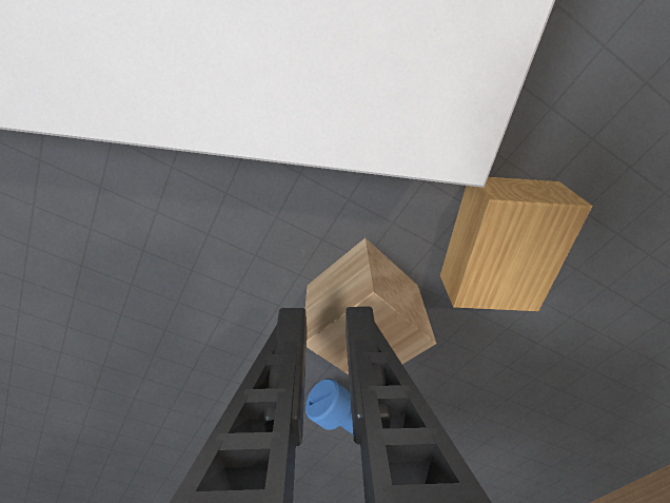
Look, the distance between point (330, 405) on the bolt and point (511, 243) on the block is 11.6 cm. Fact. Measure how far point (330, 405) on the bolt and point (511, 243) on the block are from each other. 11.6 cm
